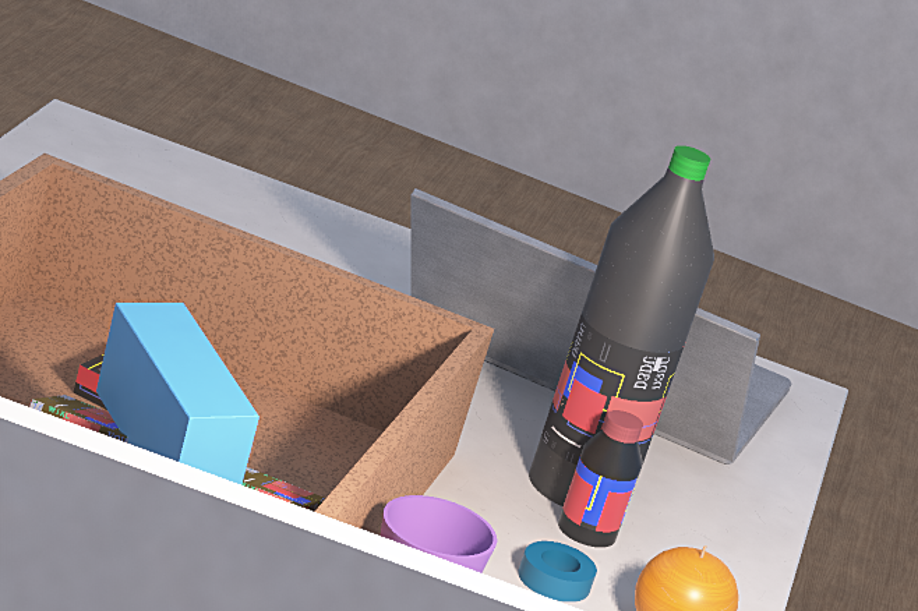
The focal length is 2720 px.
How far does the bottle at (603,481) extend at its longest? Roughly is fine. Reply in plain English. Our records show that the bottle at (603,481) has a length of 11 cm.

Along its longest axis, the bottle at (603,481) measures 11 cm.

